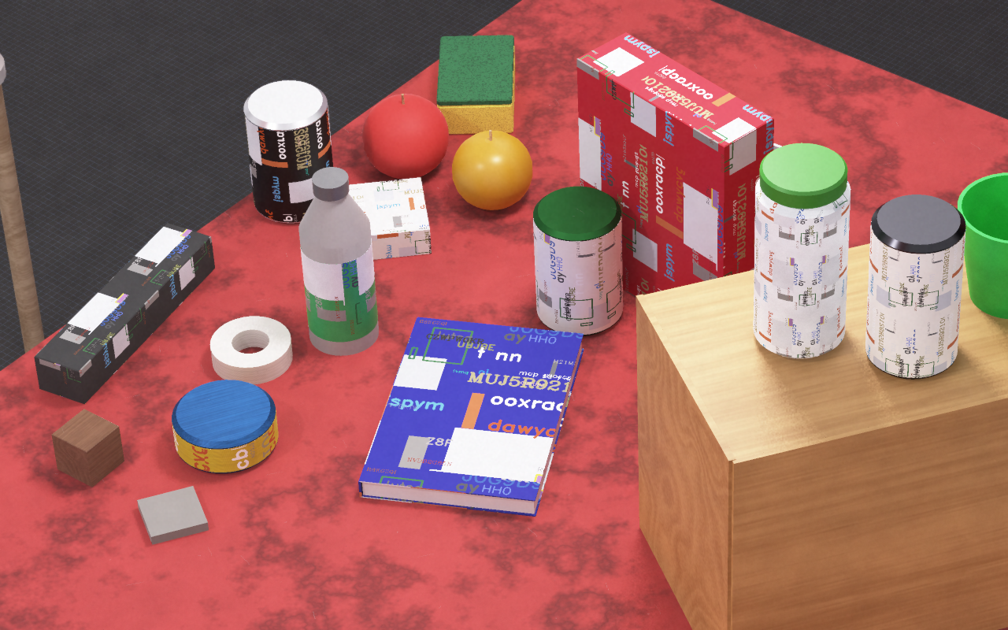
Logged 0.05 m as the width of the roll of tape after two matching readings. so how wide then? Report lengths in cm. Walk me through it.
Real size ≈ 5.0 cm (from the question)
There's nothing to calculate: the width is 5.0 cm.
